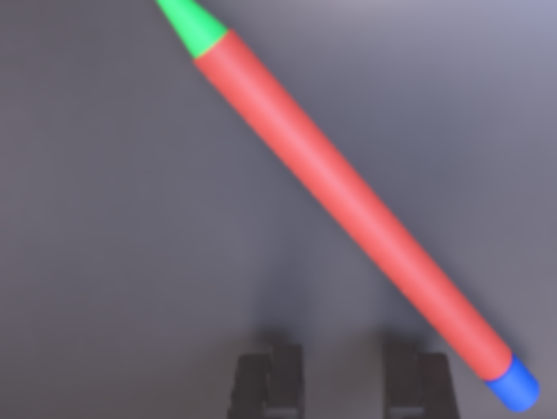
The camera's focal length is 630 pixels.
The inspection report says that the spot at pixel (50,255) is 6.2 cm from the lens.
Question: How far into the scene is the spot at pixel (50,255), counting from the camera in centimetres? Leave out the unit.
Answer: 6.2

